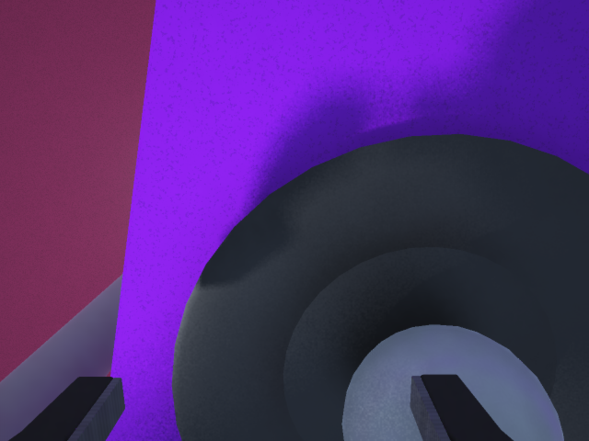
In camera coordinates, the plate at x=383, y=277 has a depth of 16.1 centimeters.
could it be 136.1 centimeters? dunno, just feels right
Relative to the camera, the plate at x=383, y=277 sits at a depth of 16.1 centimeters.
